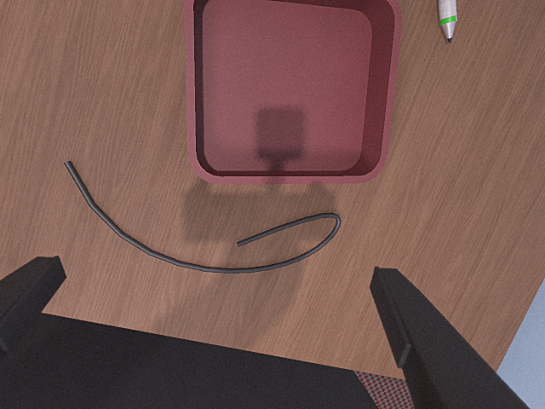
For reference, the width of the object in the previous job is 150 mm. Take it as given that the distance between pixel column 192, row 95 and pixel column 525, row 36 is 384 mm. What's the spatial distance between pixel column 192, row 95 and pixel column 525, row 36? The stated value is 384 mm.
